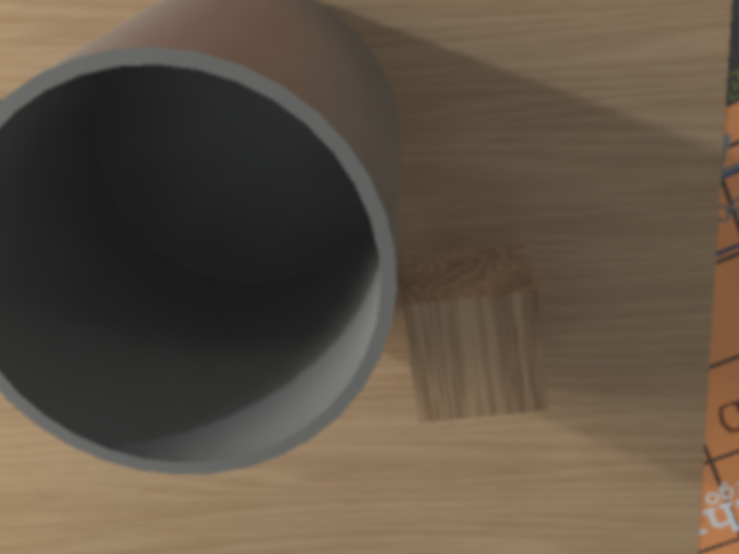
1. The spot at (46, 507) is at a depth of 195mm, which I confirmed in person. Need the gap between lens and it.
The depth is 195mm.
